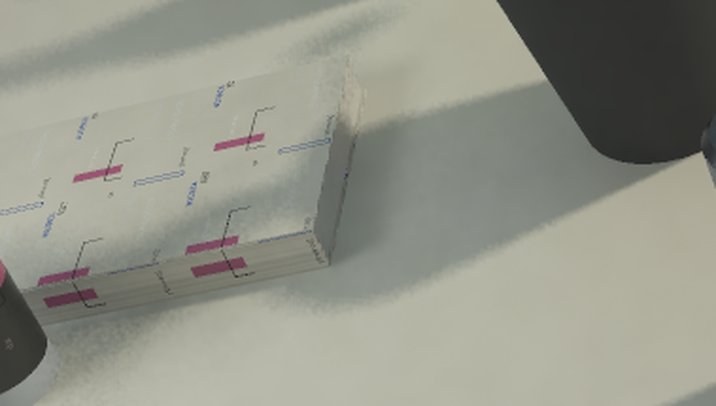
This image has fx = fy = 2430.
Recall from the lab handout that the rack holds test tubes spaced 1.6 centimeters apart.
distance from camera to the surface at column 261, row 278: 118.4 centimeters.
